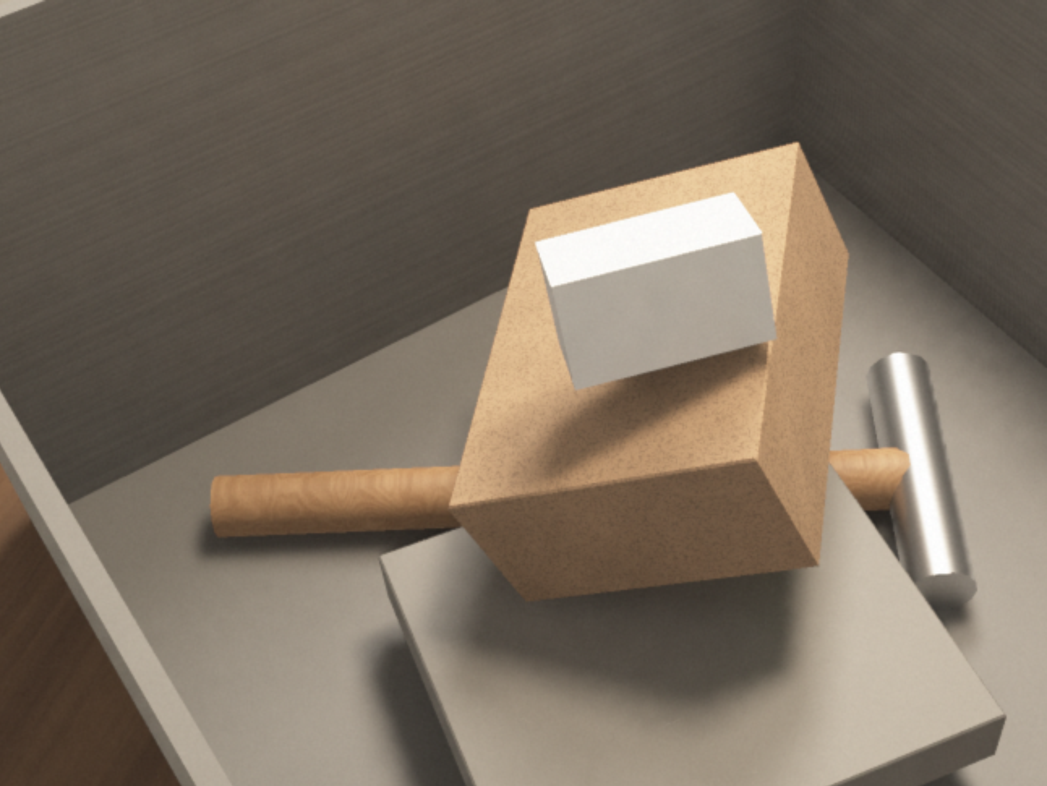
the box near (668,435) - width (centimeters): 12.2
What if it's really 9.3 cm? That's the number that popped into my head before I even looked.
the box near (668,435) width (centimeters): 12.2
